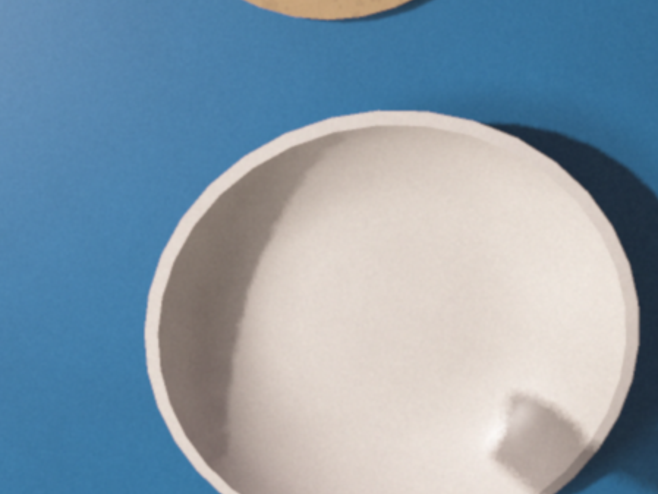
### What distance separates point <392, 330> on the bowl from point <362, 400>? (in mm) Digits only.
23

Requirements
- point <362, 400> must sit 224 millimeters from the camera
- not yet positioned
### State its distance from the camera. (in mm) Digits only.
219

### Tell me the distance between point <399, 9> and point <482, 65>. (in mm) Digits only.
24

